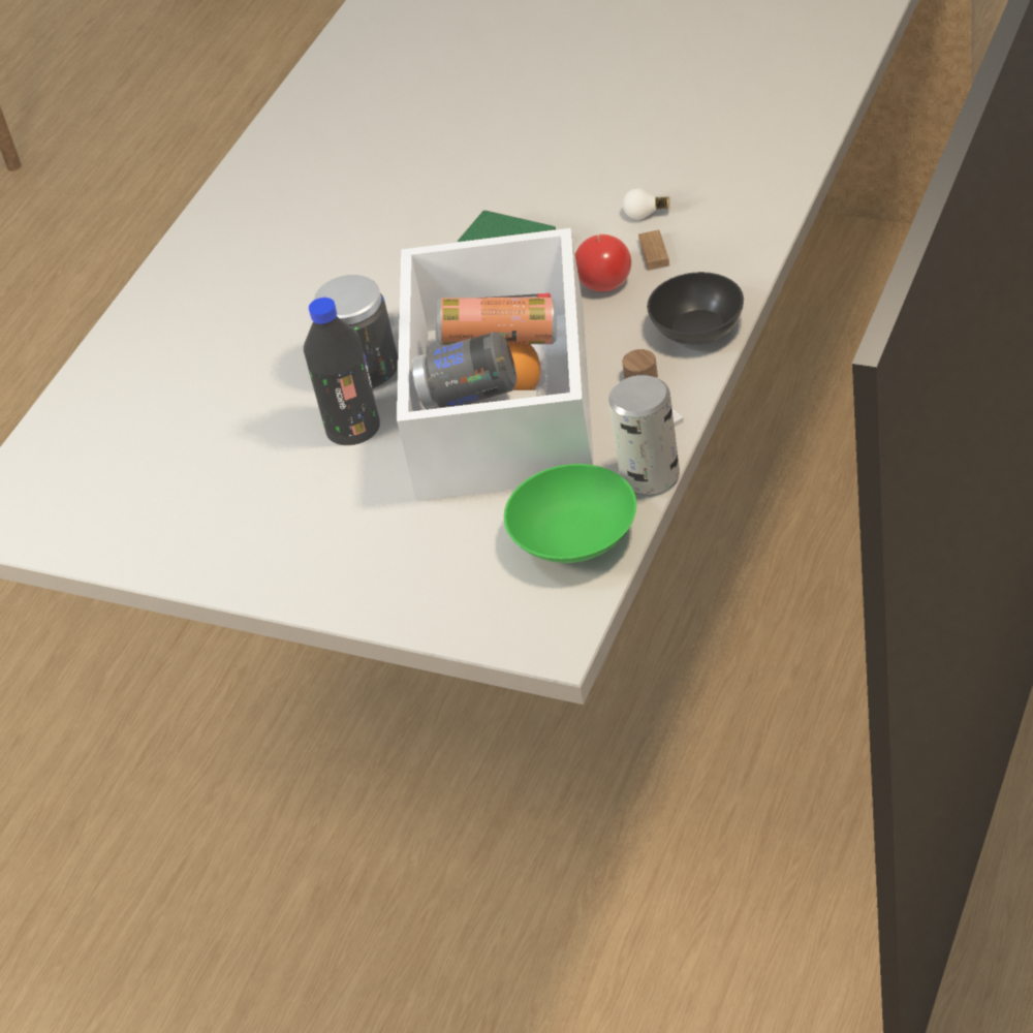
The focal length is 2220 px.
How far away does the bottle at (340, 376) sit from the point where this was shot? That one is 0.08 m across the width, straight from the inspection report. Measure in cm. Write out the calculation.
Physical size = 8.0 cm (as stated)
Edge pixels: (311, 377), (366, 364)
Size in the image = √((366 - 311)² + (377 - 364)²) = 57 px
Depth = focal length · physical size / size in the image = 2220 · 8.0 / 57 = 311.6 cm
